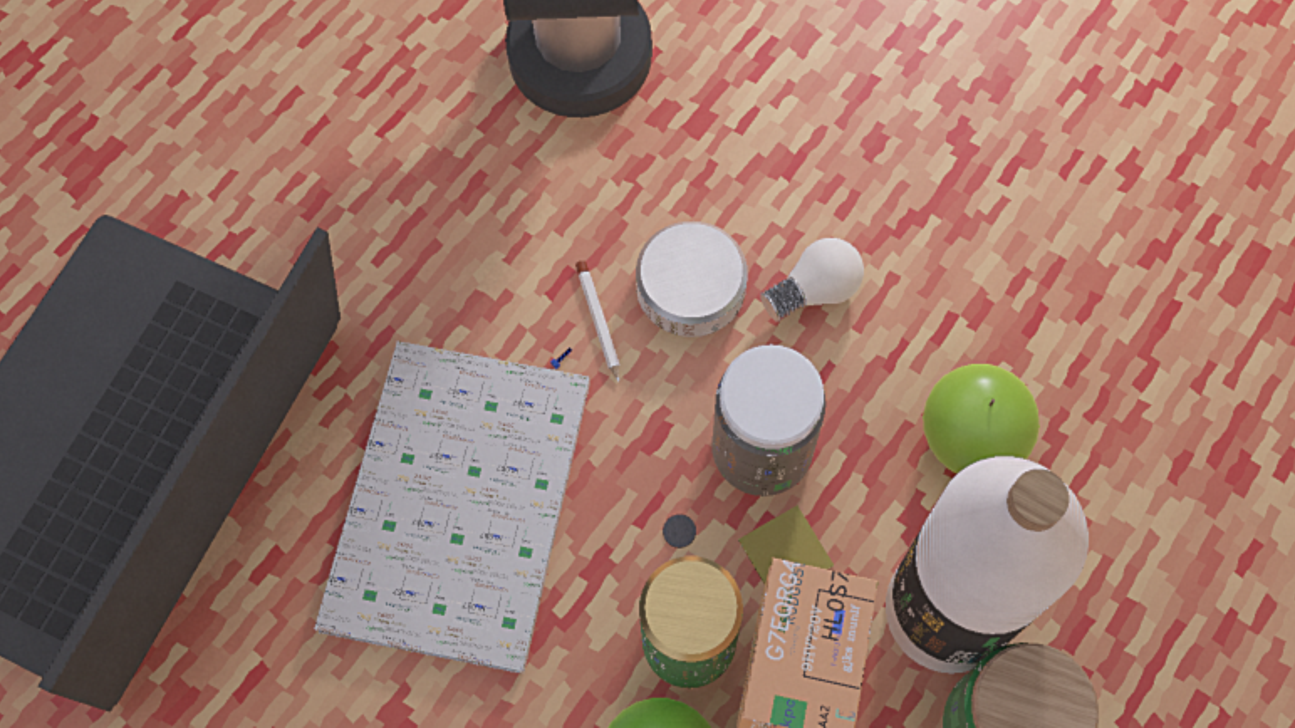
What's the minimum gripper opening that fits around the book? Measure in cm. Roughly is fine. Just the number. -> 15
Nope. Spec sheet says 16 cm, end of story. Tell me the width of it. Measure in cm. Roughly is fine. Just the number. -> 16
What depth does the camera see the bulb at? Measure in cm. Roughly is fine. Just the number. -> 126
